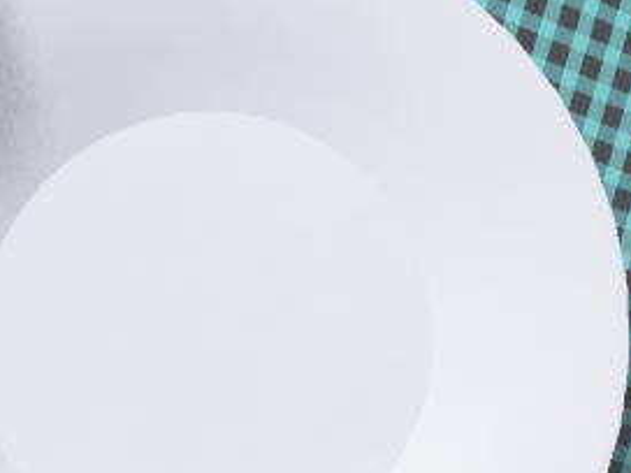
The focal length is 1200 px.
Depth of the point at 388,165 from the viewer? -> 23.9 centimeters
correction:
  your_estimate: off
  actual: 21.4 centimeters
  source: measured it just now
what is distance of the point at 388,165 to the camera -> 21.4 centimeters
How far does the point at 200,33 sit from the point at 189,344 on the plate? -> 5.2 centimeters
